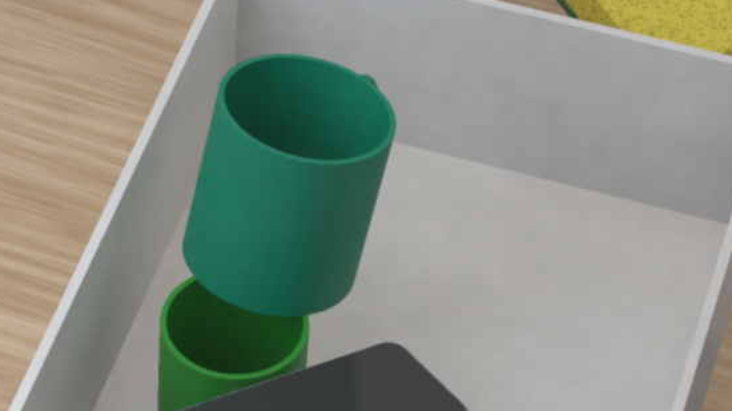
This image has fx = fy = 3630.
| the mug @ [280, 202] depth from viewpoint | 1.7 m. |
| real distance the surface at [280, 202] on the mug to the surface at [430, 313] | 0.2 m. |
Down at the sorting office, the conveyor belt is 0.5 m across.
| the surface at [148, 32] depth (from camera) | 2 m. |
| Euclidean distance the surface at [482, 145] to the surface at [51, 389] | 0.3 m. |
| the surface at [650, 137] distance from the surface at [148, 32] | 0.3 m. |
